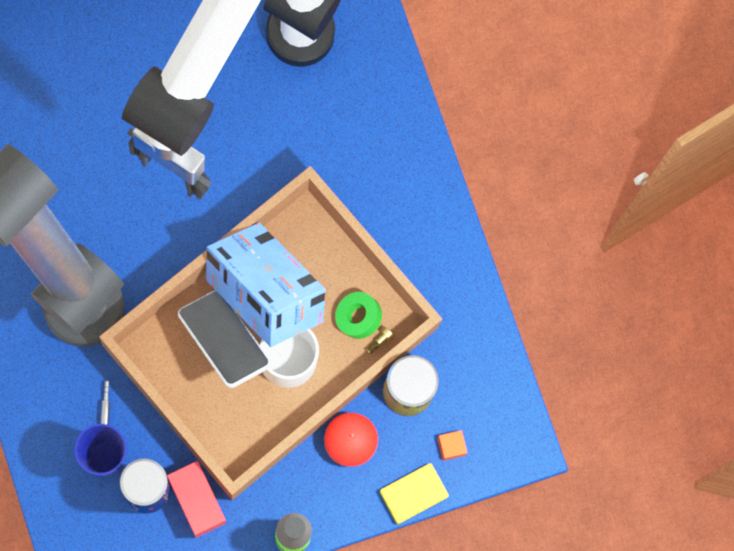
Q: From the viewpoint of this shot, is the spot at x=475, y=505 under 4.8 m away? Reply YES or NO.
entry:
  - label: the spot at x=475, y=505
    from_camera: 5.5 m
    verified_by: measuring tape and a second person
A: NO
